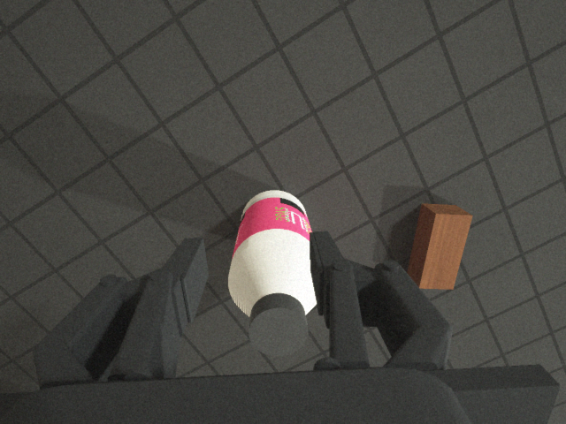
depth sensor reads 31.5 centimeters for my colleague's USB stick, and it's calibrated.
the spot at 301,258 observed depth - 19.7 centimeters.
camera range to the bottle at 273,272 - 18.6 centimeters.
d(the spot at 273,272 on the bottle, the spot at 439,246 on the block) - 18.2 centimeters.
